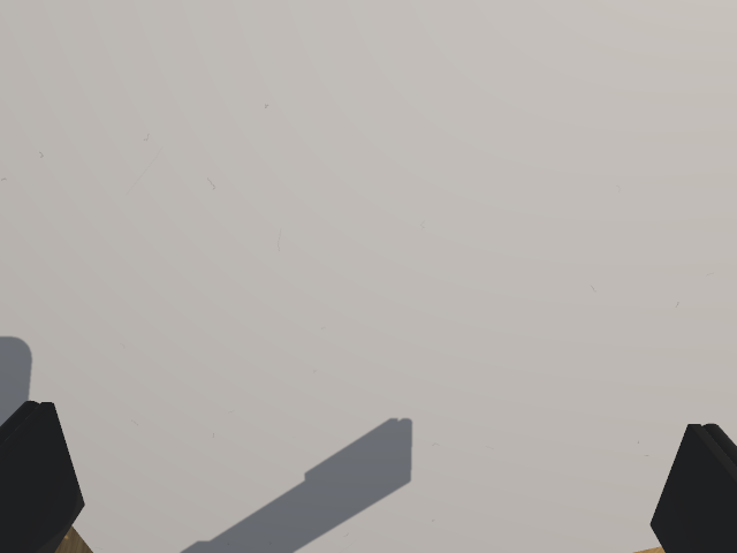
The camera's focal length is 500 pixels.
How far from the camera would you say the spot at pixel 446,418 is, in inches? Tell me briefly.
Roughly 5.4 in from the viewpoint.
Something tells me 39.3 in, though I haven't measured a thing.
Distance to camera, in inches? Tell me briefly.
Its depth is about 5.4 in.
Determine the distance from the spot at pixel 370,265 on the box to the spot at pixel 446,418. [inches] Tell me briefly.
roughly 2 in
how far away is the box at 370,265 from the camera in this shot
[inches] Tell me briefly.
4.7 in from the camera.
